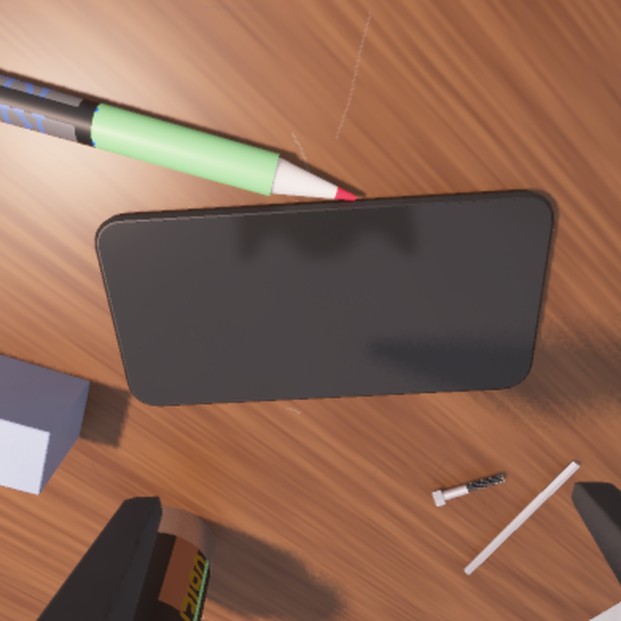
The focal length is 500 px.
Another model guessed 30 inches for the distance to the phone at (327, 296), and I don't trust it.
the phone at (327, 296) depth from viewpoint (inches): 6.9
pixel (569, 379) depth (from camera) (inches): 7.8
